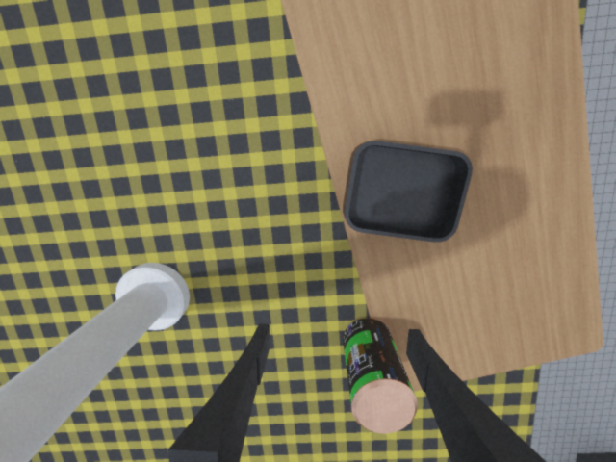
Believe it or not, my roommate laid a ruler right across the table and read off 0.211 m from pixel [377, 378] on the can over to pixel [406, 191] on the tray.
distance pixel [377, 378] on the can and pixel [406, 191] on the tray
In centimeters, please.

21.1 centimeters

